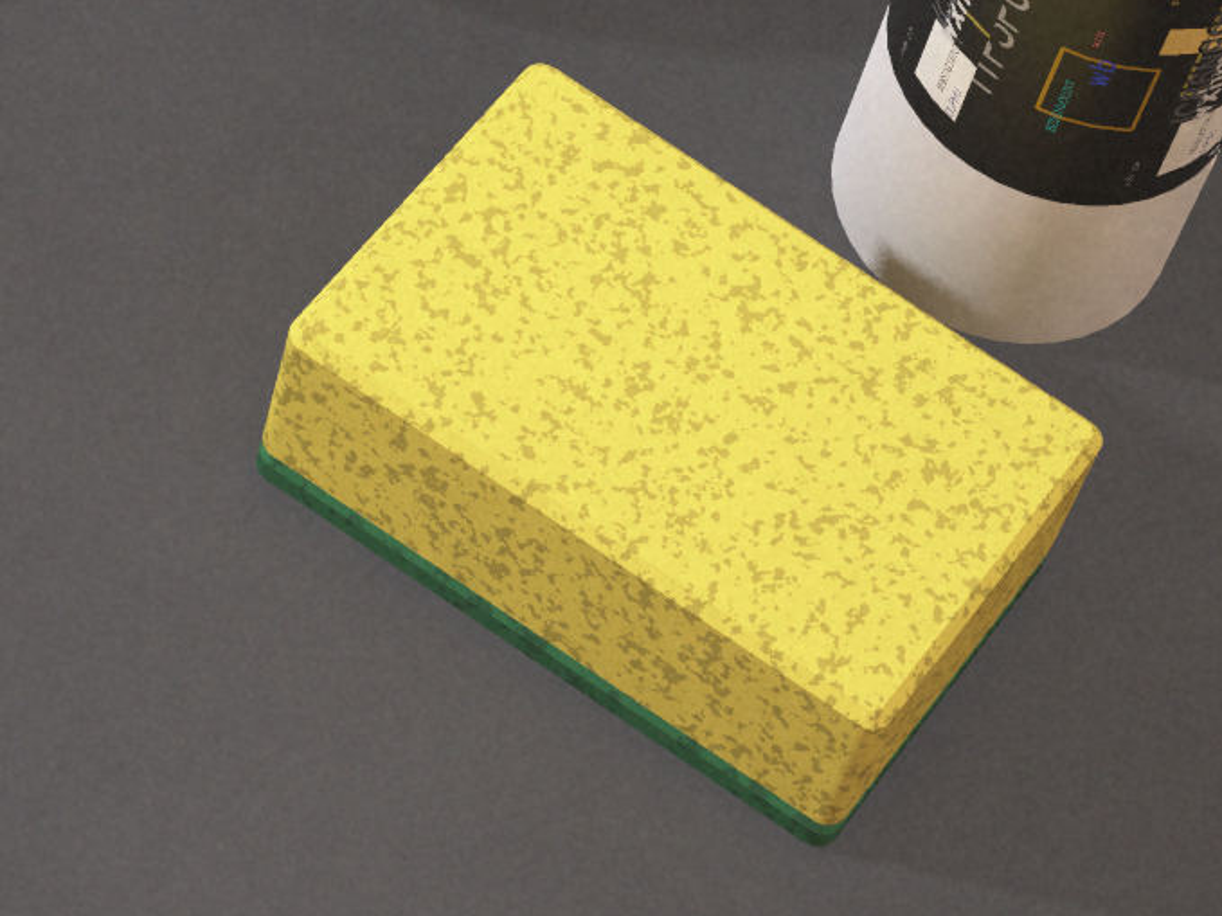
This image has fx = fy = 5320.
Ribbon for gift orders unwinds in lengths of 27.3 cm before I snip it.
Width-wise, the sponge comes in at 8 cm.
